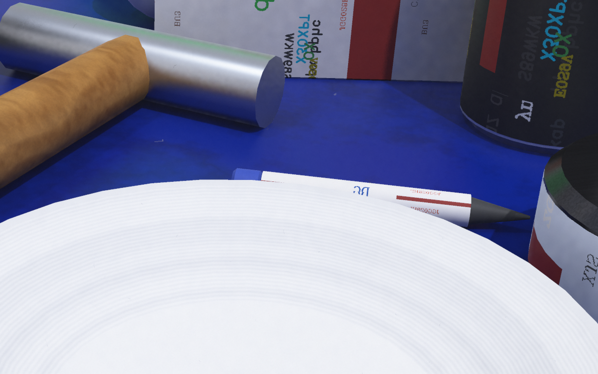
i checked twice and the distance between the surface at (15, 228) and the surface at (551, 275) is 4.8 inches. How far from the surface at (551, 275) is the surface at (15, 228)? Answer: 4.8 inches
